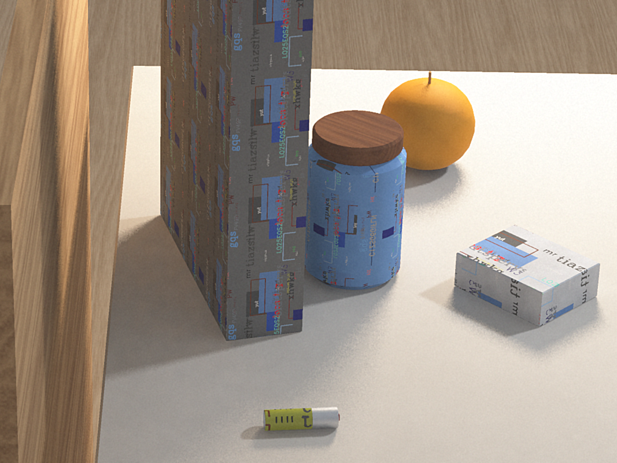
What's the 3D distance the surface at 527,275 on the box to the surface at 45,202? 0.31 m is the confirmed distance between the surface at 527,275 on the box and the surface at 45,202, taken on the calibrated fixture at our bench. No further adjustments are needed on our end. 0.31 m.
